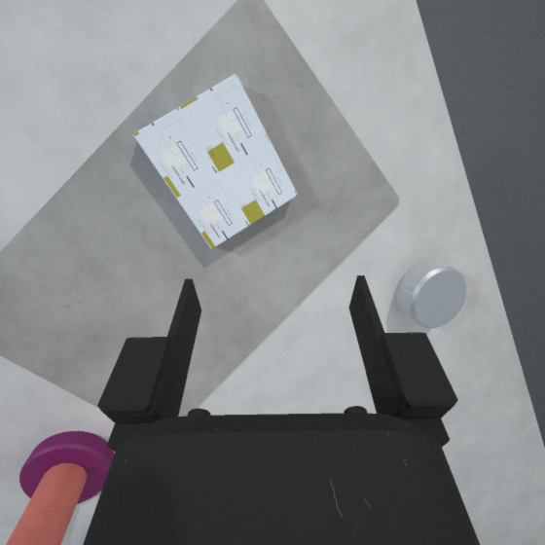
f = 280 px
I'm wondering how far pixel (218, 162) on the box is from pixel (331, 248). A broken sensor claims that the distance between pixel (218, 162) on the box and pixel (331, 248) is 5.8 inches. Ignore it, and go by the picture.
From pixel (218, 162) on the box to pixel (331, 248) it is 6.4 inches.
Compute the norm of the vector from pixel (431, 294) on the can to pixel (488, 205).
Measured point to point, pixel (431, 294) on the can and pixel (488, 205) are 53.8 inches apart.
